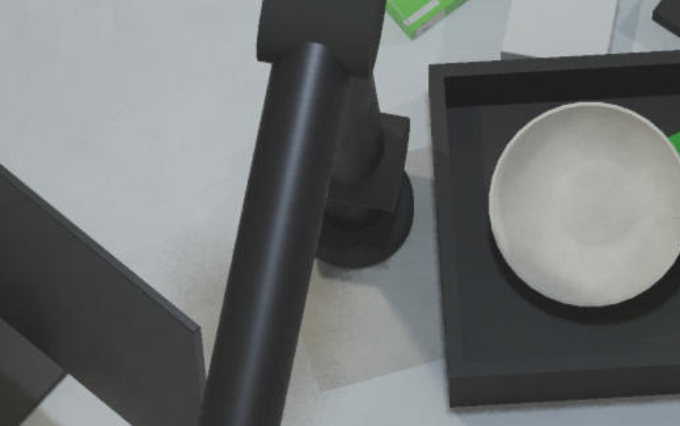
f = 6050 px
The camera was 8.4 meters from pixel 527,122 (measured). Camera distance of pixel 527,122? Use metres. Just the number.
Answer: 8.4
